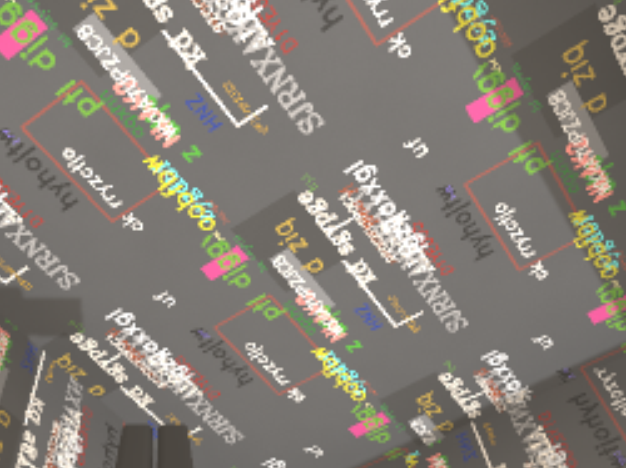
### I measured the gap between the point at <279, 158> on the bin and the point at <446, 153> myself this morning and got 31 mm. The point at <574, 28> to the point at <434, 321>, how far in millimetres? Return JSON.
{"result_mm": 65}

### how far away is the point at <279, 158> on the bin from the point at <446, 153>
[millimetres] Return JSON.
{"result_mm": 31}

